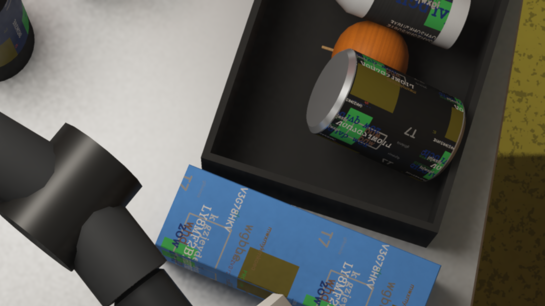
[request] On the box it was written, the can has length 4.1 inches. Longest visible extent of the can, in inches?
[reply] 4.1 inches.
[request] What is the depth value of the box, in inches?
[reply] 39.6 inches.
